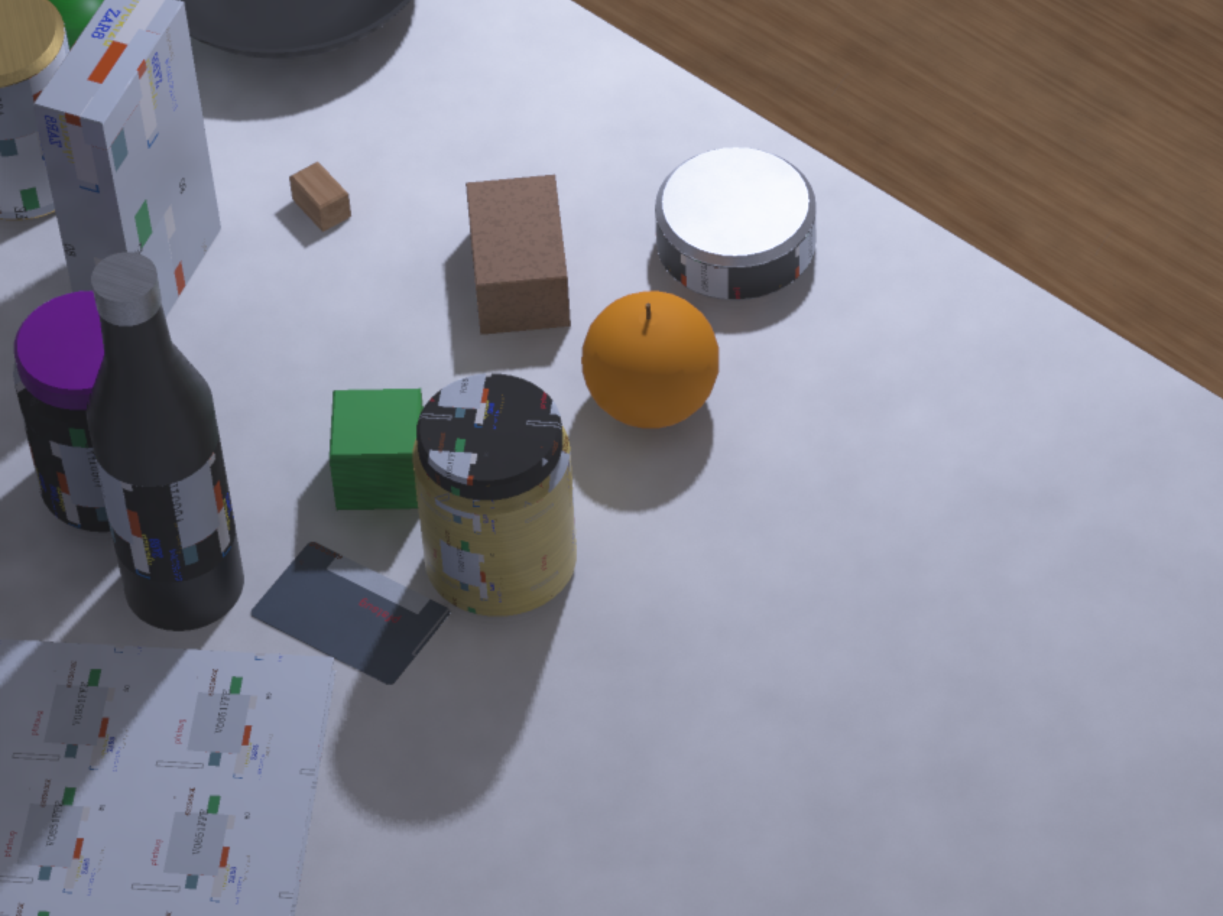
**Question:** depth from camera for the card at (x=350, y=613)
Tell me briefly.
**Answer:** Estimated at 1.98 meters.

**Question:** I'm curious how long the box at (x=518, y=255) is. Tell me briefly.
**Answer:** Estimated 0.08 meters.

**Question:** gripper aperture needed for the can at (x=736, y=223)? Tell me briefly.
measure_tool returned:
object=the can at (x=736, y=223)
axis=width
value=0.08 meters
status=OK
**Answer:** Based on your figure, 0.08 meters.

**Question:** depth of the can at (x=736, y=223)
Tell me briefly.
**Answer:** 1.99 meters from the camera.

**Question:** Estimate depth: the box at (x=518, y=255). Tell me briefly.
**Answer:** The depth is 1.98 meters.

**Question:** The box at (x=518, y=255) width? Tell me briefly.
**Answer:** 0.04 meters wide.

